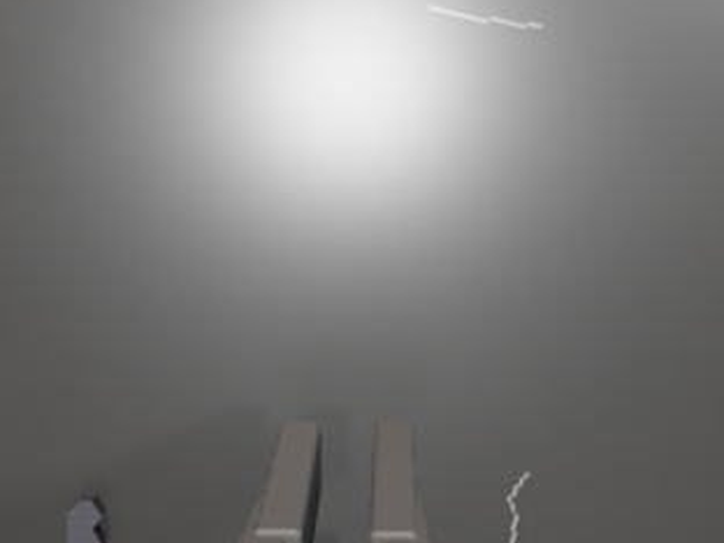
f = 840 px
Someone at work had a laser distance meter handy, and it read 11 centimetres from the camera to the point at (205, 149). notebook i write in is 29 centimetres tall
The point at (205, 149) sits 11 centimetres from the camera.
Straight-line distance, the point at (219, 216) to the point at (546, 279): 5 centimetres.
